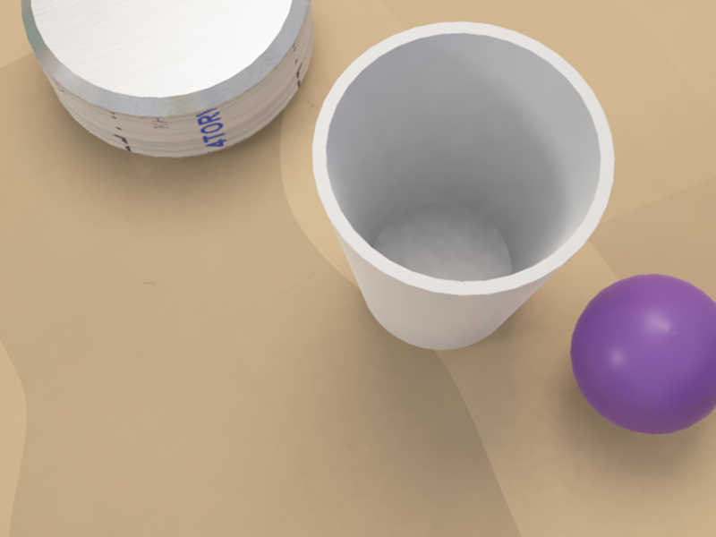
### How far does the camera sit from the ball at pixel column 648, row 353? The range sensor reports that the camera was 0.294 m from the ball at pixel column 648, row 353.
0.294 m

